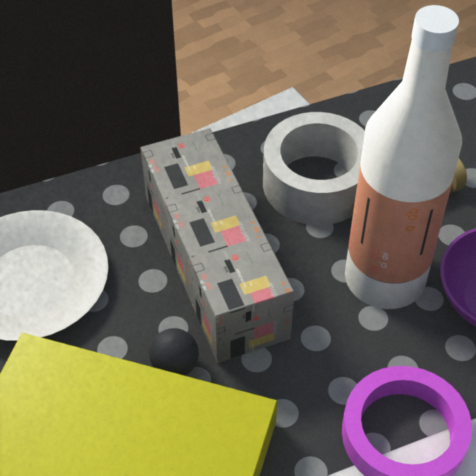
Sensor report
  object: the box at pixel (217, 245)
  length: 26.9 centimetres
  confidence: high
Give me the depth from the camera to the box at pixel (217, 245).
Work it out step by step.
True span = 26.9 cm (given)
Edge pixels: (174, 138), (264, 347)
Span in pixels = sqrt((264 - 174)**2 + (347 - 138)**2) = 228 px
Focal length ~ 960 px
Distance from the camera = focal length * true span / span in pixels = 960 * 26.9 / 228 = 113.3 cm
